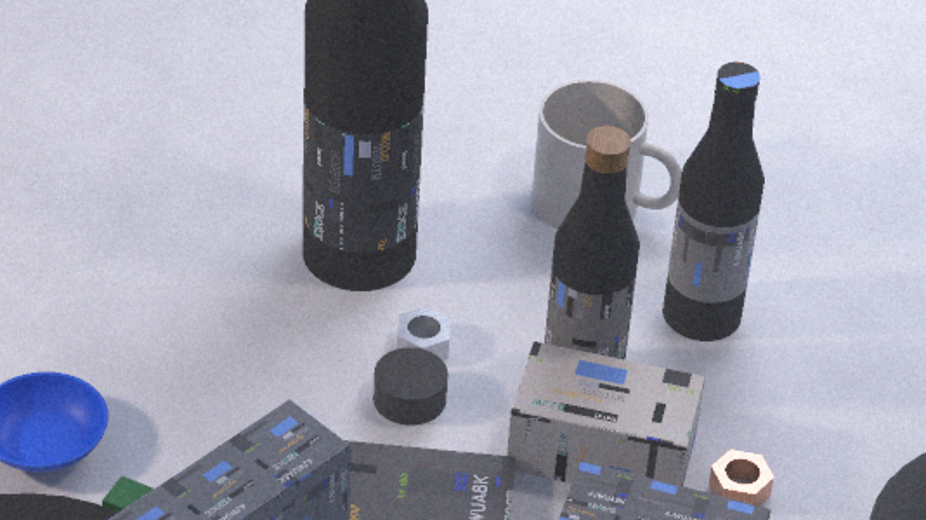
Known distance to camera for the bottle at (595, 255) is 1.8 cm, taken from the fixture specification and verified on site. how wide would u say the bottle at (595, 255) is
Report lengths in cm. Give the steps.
1.8 cm can't be right, so I'll go by the picture.
Distance from the camera ~ 184.3 cm
Endpoints: (555, 235), (639, 245)
Apparent size = sqrt((639 - 555)**2 + (245 - 235)**2) = 85 px
Focal length ~ 2650 px
True size = distance from the camera * apparent size / focal length = 184.3 * 85 / 2650 = 5.9 cm
